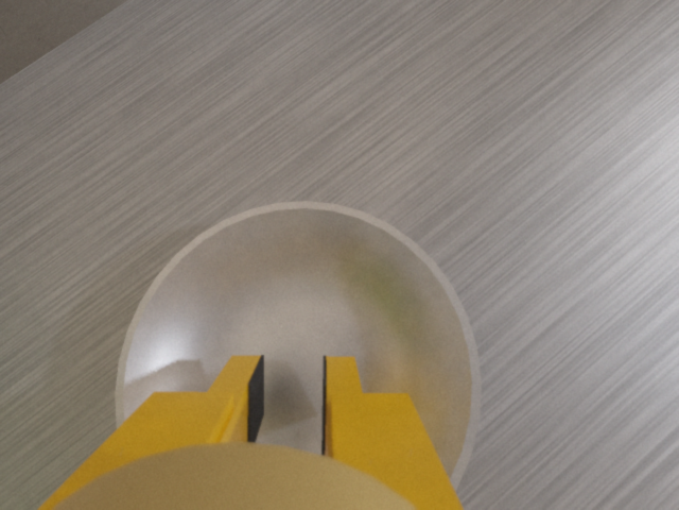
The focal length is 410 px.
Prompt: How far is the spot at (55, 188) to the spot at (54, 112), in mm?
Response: roughly 45 mm

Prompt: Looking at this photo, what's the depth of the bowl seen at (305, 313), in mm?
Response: roughly 167 mm

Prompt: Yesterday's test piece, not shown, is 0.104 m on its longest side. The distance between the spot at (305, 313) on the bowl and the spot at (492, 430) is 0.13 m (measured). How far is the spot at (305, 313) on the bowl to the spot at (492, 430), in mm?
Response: 130 mm

